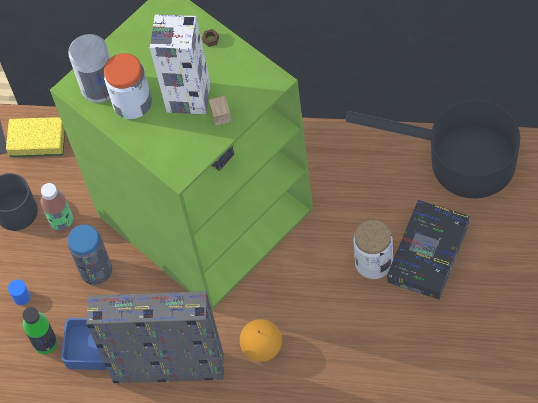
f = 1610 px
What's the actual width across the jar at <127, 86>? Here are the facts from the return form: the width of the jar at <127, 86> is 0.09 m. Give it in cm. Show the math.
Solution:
Actual size = 9.0 cm (given)
Answer: 9.0 cm
